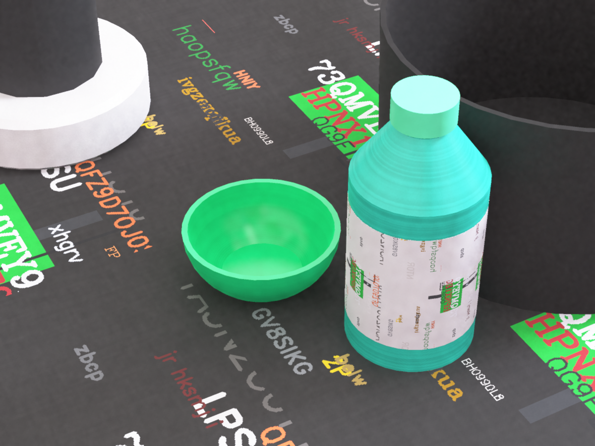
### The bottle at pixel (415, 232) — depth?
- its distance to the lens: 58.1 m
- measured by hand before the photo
It looks closer to 58.1 centimetres, so I'd double-check that 58.1 m.

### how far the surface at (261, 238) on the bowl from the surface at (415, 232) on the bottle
approximately 14.3 centimetres

